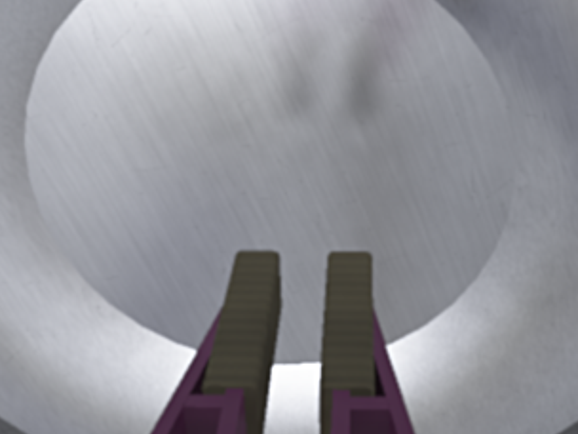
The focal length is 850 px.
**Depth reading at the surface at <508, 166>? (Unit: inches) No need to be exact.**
8

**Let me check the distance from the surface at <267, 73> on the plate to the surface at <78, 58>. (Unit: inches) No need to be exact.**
2

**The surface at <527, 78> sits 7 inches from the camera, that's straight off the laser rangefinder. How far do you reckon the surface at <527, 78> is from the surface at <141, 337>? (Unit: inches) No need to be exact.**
5

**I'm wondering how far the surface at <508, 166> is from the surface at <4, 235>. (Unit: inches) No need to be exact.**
5

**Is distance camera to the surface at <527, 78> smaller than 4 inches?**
No.

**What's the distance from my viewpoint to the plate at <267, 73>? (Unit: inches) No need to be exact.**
7

